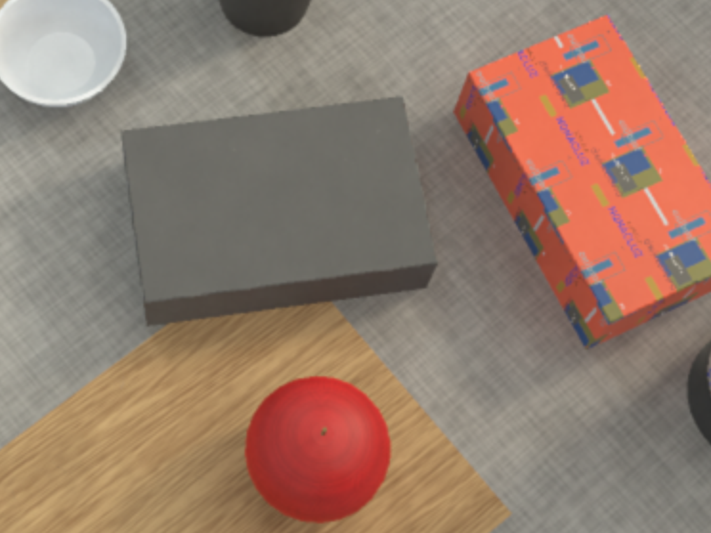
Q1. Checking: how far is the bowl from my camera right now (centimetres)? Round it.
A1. 96

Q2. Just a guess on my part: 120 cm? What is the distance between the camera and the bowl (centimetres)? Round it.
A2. 96

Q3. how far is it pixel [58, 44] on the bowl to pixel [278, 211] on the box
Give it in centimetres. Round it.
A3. 19

